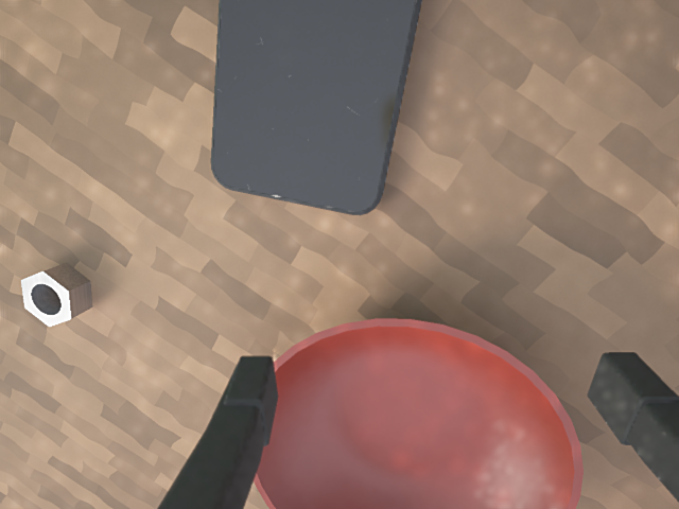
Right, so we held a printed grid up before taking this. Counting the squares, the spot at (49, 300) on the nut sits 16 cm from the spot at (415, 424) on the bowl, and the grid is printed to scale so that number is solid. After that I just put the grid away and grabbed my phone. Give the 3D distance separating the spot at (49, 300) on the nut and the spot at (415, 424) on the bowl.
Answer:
I get 16 cm.
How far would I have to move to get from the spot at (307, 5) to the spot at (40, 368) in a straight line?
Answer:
Straight line: 19.7 cm.
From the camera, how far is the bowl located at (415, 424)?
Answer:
Depth: 15.1 cm.
